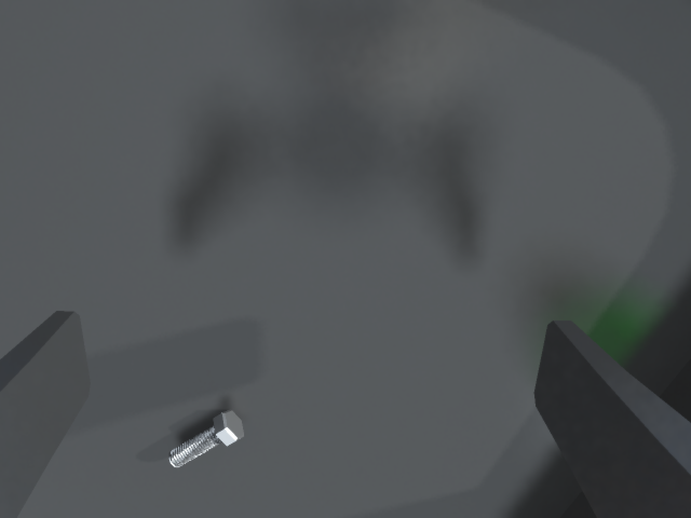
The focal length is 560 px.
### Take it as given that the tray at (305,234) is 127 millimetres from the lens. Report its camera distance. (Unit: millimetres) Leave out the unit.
127

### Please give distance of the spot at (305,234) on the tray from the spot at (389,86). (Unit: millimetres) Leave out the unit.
37

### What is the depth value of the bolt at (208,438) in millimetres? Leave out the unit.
142

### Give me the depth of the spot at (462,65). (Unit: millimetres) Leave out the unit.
114

